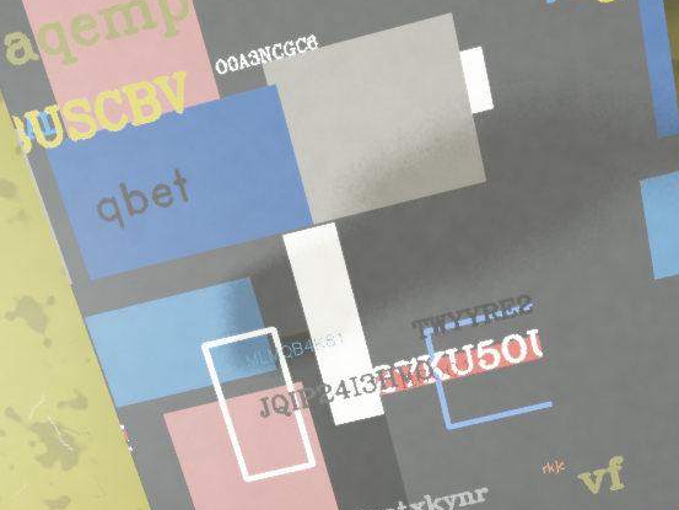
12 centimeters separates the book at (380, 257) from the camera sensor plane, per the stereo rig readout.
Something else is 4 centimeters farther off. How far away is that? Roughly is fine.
16 centimeters
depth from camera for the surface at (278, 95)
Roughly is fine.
11 centimeters
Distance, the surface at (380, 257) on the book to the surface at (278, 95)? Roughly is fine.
3 centimeters
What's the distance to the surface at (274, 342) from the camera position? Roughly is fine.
12 centimeters
